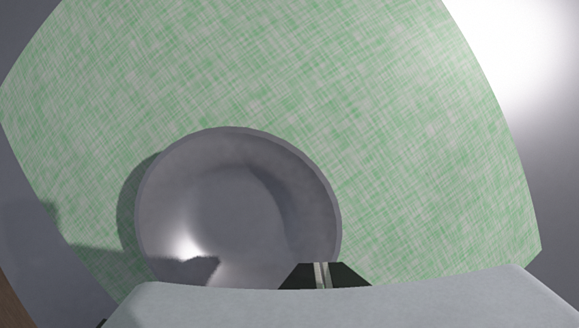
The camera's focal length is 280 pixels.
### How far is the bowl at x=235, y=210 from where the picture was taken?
0.171 m

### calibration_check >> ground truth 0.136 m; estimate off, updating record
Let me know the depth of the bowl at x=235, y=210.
0.136 m

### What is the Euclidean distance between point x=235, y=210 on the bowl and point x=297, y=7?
0.103 m

